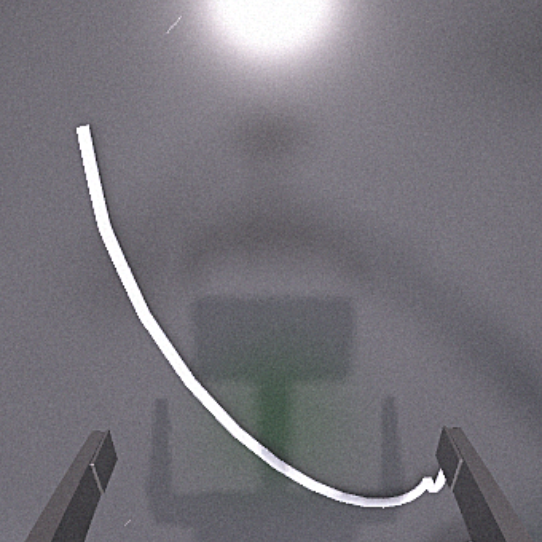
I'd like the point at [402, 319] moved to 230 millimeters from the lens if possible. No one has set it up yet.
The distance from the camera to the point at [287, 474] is 219 millimeters.
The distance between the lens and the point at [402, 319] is 197 millimeters.
